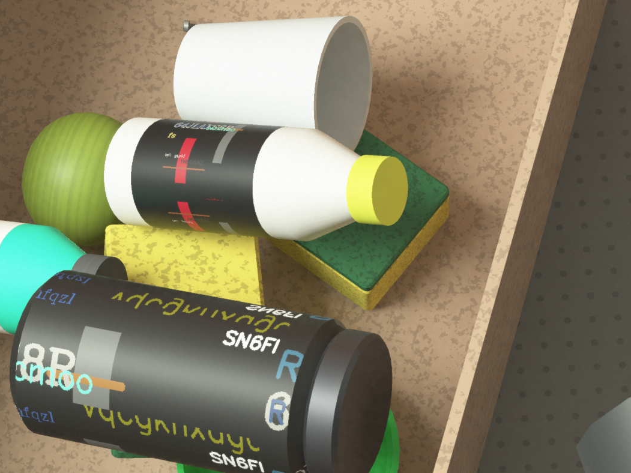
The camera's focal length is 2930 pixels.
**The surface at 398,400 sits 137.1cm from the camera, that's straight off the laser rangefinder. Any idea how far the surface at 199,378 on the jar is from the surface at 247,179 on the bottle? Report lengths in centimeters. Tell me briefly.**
Straight line: 12.3cm.

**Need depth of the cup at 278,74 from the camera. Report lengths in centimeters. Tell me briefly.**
133.7cm.

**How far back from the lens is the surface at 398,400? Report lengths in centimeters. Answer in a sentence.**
No need to estimate: it's 137.1cm.

